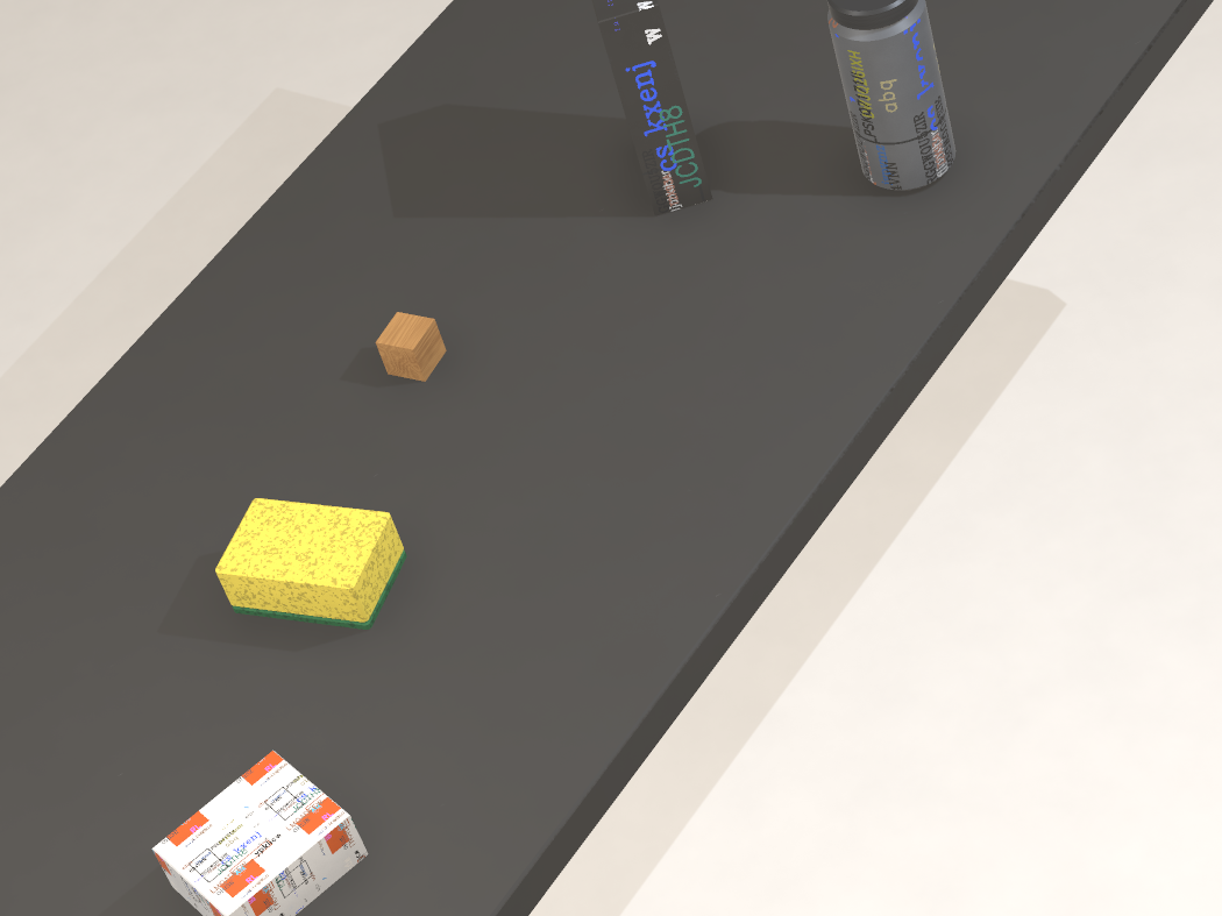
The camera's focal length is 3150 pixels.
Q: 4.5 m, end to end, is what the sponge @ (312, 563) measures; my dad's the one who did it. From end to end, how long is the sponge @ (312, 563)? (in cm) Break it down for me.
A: 4.5 m can't be right, so I'll go by the picture.
Depth ≈ 191.2 cm
Edge pixels: (225, 551), (397, 573)
Span in the image = sqrt((397 - 225)^2 + (573 - 551)^2) = 173 px
True span = depth * span in the image / focal length = 191.2 * 173 / 3150 = 10.5 cm
